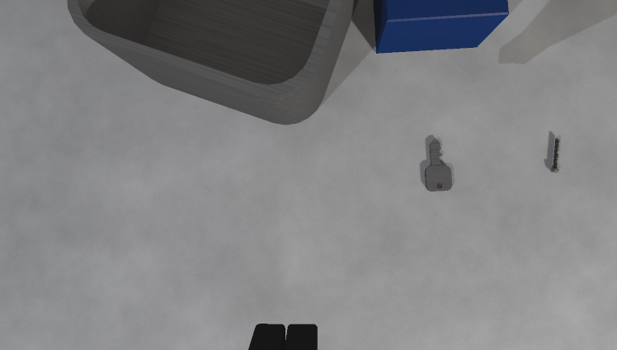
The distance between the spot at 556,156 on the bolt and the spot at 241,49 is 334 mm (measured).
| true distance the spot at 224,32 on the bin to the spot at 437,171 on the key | 260 mm |
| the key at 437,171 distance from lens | 387 mm |
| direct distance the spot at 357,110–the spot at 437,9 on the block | 119 mm |
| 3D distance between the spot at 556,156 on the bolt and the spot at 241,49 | 334 mm |
